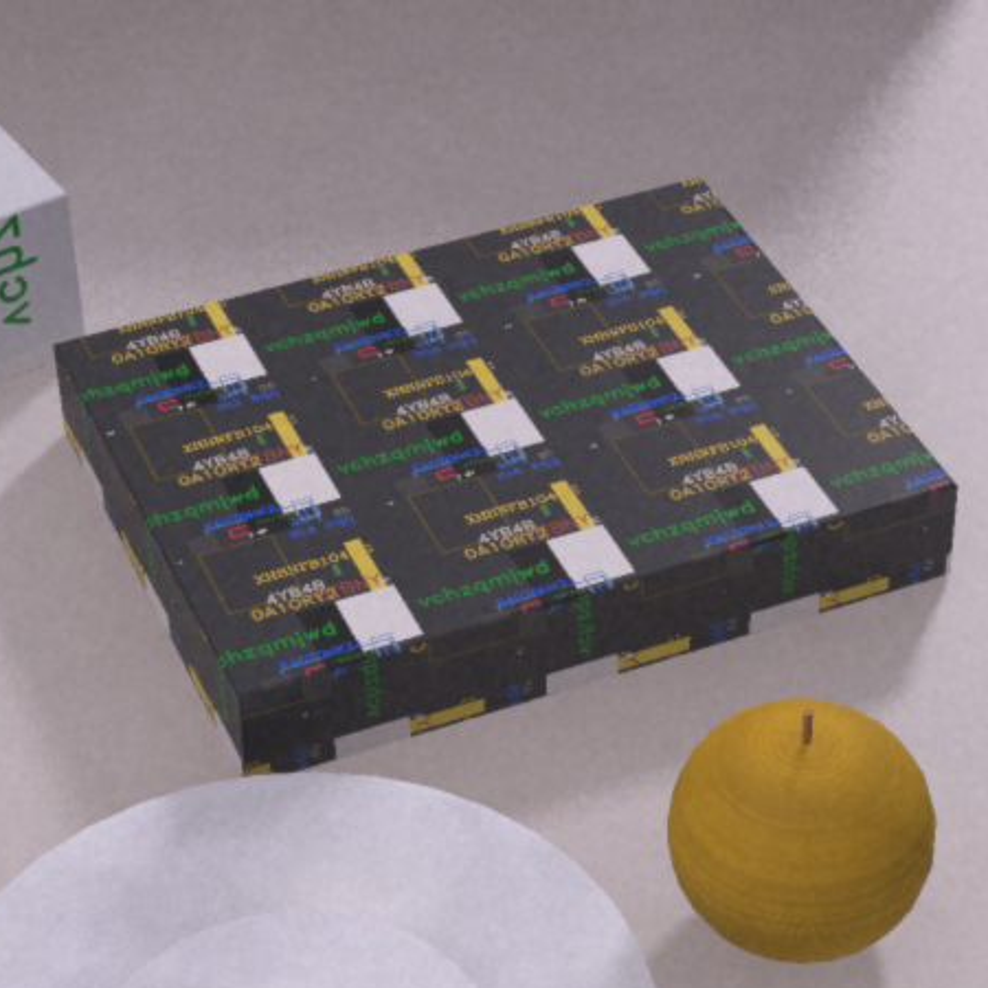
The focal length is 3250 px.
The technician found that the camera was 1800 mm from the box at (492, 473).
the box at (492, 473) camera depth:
1800 mm
